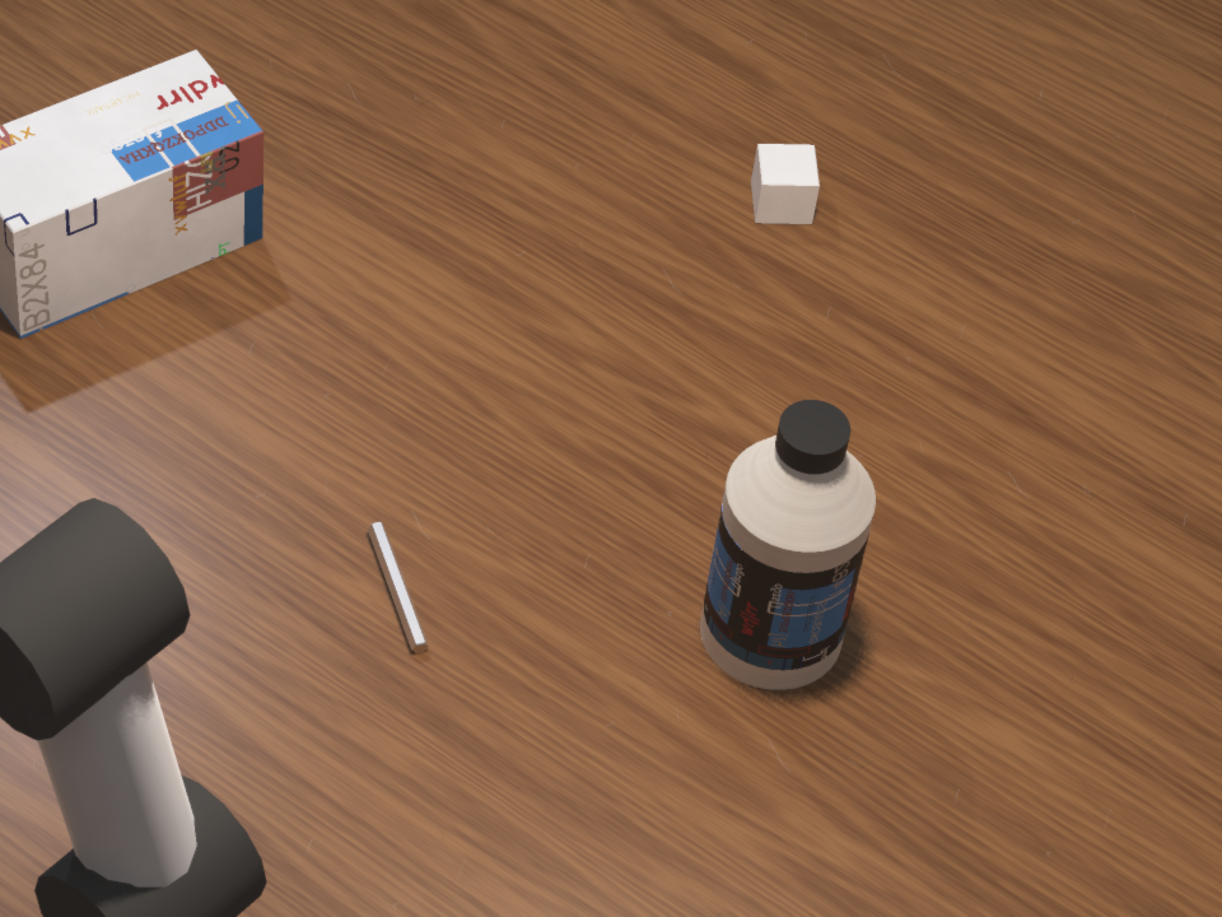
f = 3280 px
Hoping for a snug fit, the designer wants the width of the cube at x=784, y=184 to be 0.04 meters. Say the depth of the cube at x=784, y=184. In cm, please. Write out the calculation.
Actual size ≈ 3.3 cm
Opposite edges: (751, 184), (819, 184)
Size in the image = 819 - 751 = 68 px
Distance from the camera = focal length * actual size / size in the image = 3280 * 3.3 / 68 = 159.2 cm
